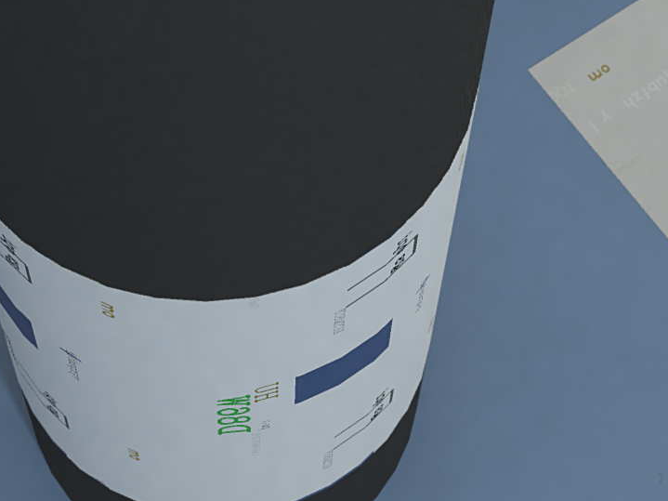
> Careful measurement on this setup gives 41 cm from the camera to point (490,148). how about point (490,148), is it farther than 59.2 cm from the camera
Nope.
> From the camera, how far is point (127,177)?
That's 23.3 cm.
